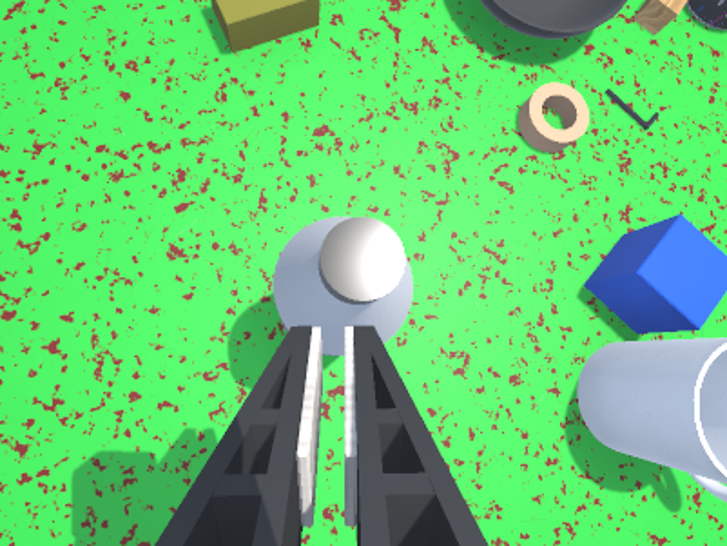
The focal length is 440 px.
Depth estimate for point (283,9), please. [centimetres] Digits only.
35.2

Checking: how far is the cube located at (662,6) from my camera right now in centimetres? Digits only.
41.7

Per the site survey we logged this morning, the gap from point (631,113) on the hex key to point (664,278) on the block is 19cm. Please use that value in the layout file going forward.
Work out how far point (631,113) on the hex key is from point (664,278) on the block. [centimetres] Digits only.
19

